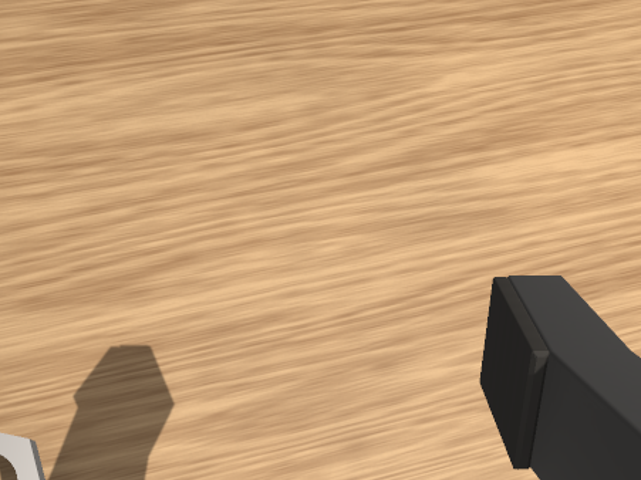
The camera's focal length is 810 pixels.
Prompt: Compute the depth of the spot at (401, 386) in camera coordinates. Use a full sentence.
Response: Relative to the camera, the spot at (401, 386) sits at a depth of 9.1 inches.

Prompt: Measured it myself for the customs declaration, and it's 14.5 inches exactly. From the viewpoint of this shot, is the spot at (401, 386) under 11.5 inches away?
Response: no

